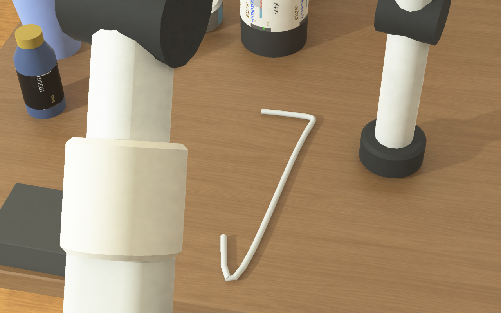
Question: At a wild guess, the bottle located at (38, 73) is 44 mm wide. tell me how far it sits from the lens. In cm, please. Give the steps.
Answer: Real size: about 4.7 cm
Endpoints: (17, 76), (58, 66)
Size in the image = sqrt((58 - 17)^2 + (76 - 66)^2) = 42 px
Focal length: about 810 px
Distance = focal length * real size / size in the image = 810 * 4.7 / 42 = 90.6 cm
